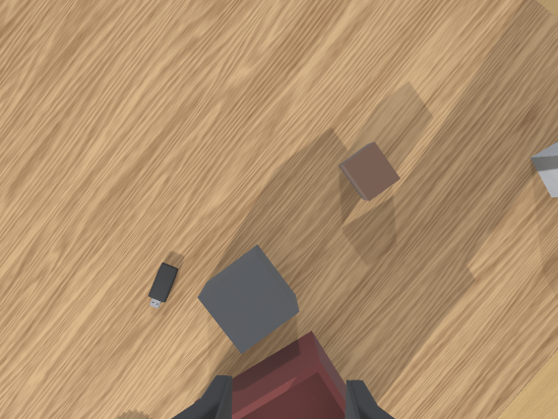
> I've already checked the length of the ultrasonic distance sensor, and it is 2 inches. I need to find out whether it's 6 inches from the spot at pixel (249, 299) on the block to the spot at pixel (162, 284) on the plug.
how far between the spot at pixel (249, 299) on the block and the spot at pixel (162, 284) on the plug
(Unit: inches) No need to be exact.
~3 inches.
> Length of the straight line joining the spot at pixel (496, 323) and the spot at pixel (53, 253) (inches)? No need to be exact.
~15 inches.
